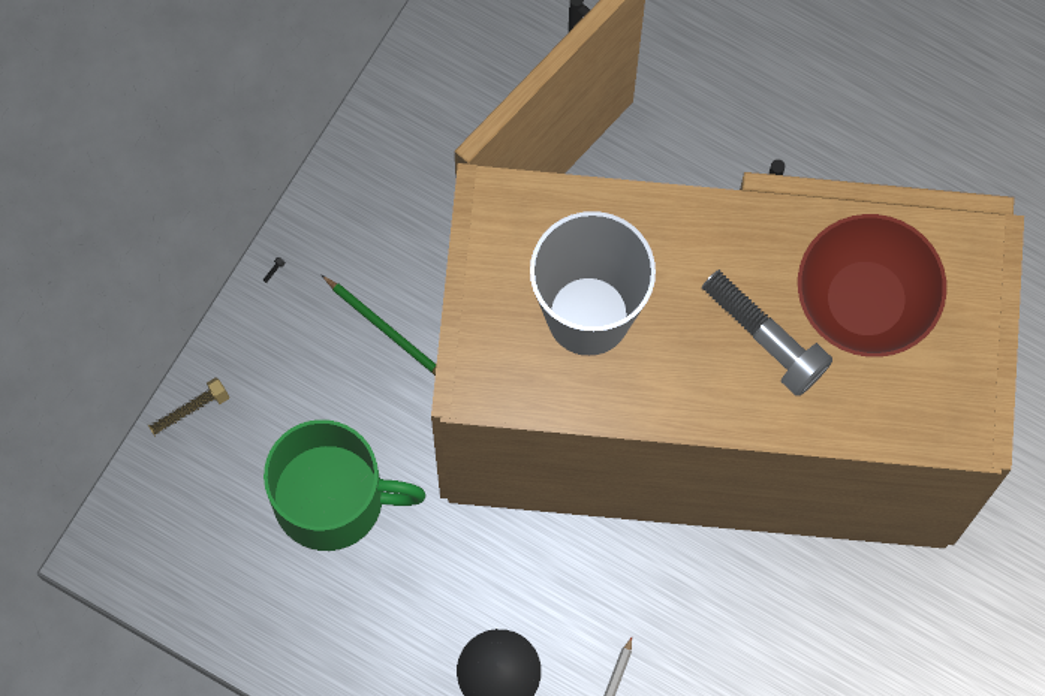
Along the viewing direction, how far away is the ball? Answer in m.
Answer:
2.09
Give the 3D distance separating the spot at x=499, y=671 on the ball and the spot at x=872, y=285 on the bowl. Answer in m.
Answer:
0.42
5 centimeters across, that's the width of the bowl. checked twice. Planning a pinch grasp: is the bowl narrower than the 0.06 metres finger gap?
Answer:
yes
